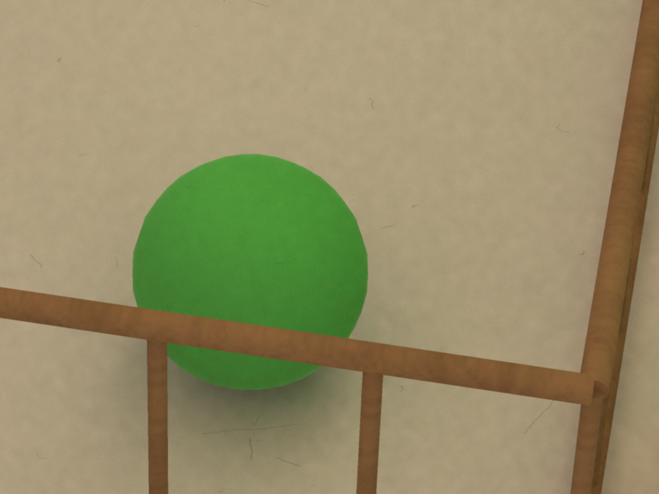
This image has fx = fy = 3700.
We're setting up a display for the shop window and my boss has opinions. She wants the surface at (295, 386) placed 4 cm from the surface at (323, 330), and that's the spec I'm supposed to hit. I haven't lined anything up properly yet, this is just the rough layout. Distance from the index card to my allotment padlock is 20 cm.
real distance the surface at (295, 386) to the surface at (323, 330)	3 cm.
